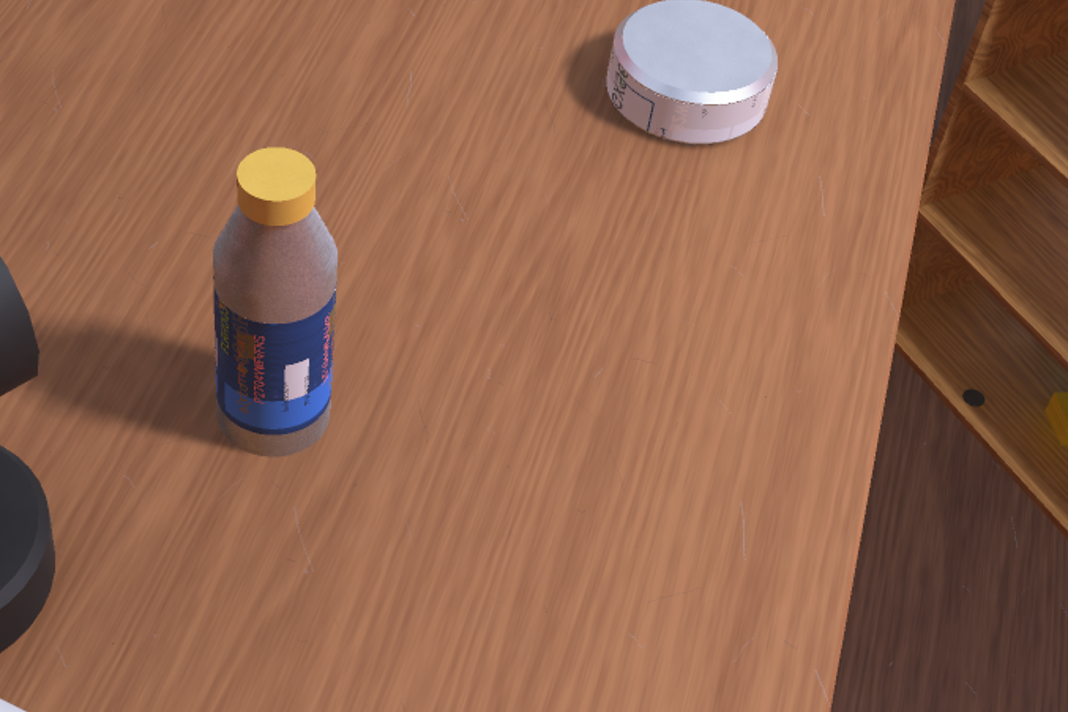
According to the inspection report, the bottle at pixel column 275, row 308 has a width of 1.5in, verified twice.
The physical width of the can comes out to 2.6in.
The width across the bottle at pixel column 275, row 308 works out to 1.5in.
